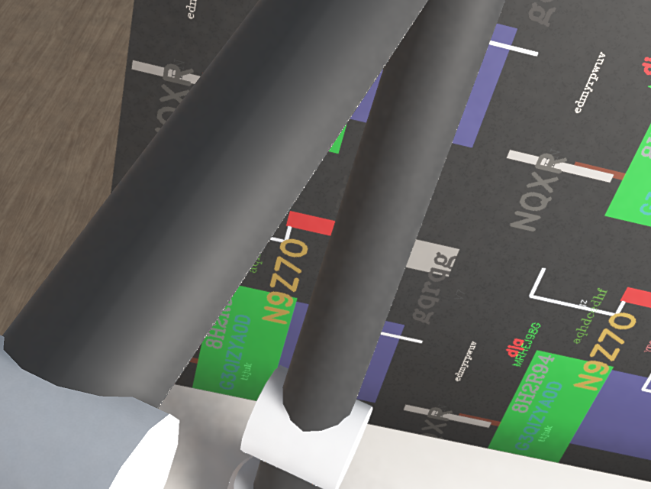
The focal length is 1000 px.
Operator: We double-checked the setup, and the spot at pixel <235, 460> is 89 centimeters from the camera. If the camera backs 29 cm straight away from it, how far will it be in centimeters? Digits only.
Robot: 118
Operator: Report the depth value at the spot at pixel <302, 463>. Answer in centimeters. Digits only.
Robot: 74.9
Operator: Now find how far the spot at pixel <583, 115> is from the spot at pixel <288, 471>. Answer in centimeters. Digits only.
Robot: 39.4
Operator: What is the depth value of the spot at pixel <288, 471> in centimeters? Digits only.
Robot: 76.4
